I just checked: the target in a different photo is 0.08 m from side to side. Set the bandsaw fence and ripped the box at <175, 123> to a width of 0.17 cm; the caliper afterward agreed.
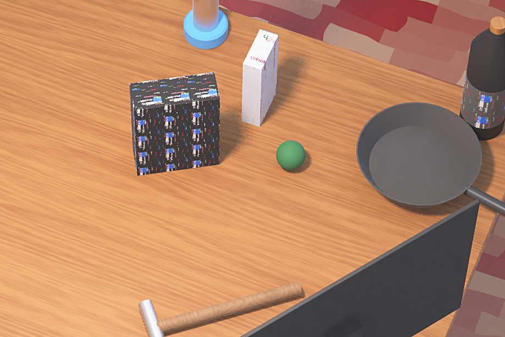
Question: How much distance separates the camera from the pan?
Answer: Around 4.05 m

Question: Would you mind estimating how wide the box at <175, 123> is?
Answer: Roughly 0.17 m. The 0.17 cm figure must have the wrong number or unit.

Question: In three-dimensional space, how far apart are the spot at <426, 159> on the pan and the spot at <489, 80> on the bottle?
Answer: Around 0.22 m

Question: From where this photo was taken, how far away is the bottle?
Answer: Around 3.93 m

